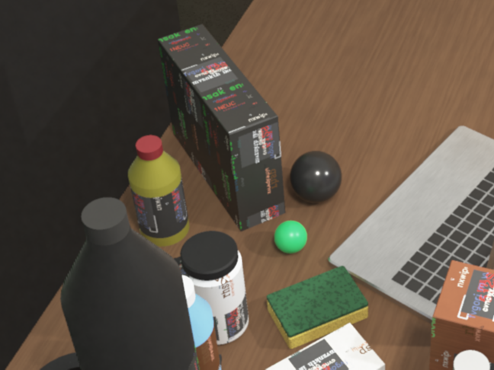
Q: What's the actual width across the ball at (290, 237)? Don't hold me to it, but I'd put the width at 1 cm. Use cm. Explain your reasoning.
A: Distance from the camera ~ 126.6 cm
Edge pixels: (274, 237), (306, 237)
Apparent size = 306 - 274 = 32 px
Focal length ~ 1050 px
True size = distance from the camera * apparent size / focal length = 126.6 * 32 / 1050 = 3.9 cm
